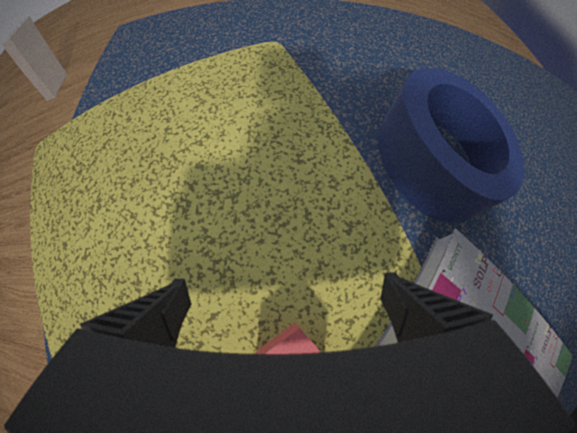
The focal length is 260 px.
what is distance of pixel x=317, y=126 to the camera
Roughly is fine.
0.18 meters
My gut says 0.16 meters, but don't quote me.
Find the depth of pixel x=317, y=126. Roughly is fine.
0.18 meters
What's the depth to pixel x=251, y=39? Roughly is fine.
0.21 meters
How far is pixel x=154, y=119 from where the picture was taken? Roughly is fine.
0.17 meters
